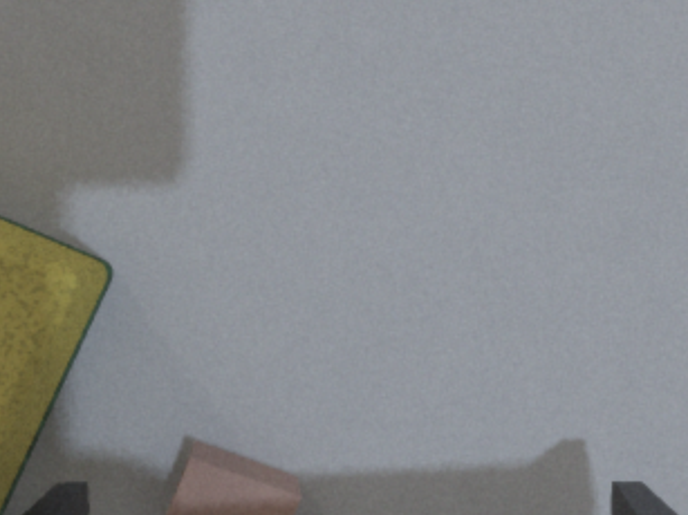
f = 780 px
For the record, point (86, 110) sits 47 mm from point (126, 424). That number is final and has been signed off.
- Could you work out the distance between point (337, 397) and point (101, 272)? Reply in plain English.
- I get 40 mm.
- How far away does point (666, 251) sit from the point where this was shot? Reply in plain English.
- 127 mm.
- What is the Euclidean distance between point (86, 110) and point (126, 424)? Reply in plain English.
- That's given as 47 mm.
